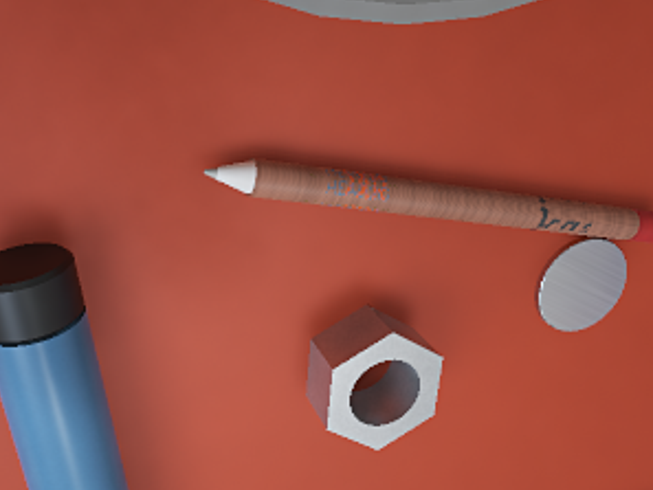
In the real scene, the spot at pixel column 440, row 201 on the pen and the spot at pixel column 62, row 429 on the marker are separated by 87 mm, point to point.
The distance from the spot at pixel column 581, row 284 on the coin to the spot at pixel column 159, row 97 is 113 mm.
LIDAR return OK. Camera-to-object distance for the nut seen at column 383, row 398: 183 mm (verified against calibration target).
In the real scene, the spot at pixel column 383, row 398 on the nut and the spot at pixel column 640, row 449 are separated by 101 mm, point to point.
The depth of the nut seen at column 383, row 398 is 183 mm.
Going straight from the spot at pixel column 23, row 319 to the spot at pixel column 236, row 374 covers 59 mm.
